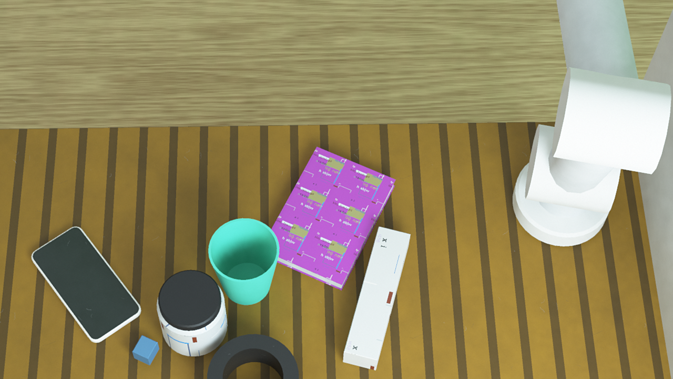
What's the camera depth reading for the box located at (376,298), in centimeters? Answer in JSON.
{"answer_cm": 169}
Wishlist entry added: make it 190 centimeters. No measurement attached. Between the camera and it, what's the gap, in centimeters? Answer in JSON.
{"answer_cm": 169}
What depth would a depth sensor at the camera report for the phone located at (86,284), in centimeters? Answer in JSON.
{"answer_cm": 172}
